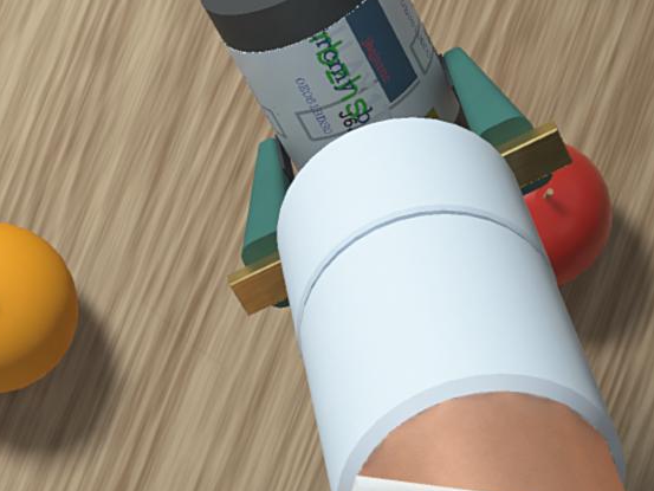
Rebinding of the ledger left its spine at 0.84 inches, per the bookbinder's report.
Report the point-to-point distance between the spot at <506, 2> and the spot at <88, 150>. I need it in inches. About 7.7 inches
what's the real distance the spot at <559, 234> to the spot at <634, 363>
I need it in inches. About 3.2 inches
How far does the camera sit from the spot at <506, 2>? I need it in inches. About 35.7 inches
